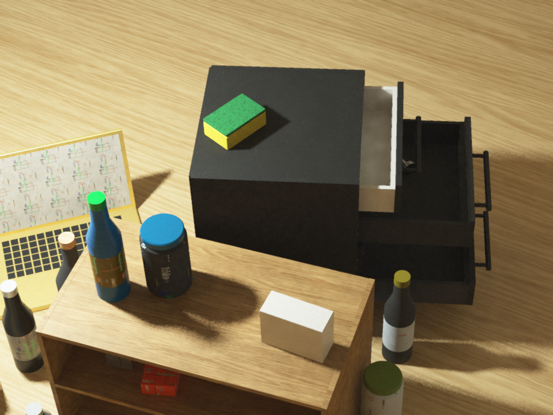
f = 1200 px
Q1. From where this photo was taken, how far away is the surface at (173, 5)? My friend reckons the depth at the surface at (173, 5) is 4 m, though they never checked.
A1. 3.2 m.

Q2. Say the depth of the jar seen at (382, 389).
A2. 2.15 m.

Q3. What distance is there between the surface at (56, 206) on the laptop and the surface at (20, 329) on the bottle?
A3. 0.41 m.

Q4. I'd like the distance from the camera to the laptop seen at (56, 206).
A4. 2.61 m.

